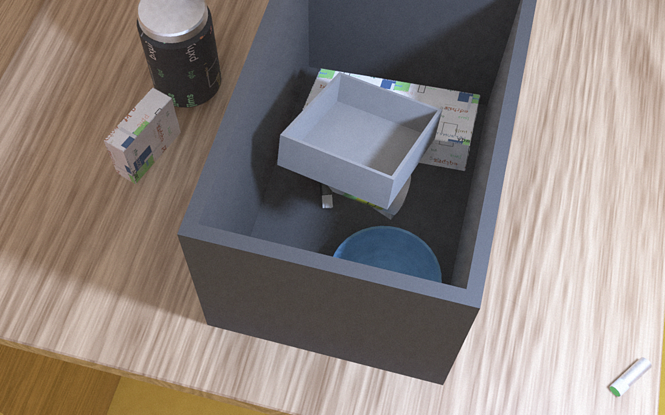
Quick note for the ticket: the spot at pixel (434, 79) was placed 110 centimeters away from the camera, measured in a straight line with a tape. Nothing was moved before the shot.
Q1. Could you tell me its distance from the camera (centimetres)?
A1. 110 centimetres.

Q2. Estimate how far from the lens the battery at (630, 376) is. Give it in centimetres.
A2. 92.7 centimetres.

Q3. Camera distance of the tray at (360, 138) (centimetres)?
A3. 93.1 centimetres.

